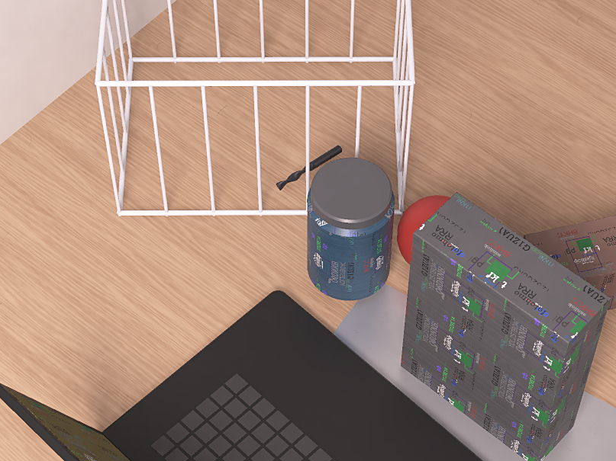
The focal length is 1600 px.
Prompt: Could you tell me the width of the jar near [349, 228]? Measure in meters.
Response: 0.08

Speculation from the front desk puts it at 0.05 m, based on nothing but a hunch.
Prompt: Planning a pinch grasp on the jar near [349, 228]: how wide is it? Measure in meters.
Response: 0.08

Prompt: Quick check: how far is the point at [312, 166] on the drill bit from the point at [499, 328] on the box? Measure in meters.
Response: 0.39

